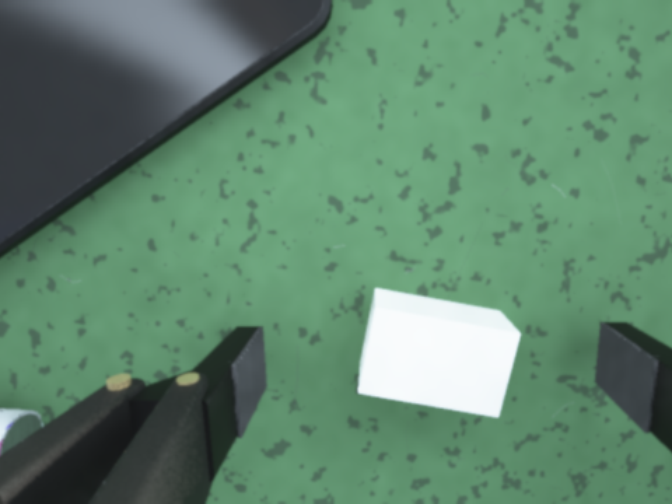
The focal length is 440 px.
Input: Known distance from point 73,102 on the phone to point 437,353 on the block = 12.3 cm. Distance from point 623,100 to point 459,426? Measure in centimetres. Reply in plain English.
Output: Straight line: 11.5 cm.
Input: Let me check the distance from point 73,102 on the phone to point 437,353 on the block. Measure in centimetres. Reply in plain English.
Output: It comes to 12.3 cm.
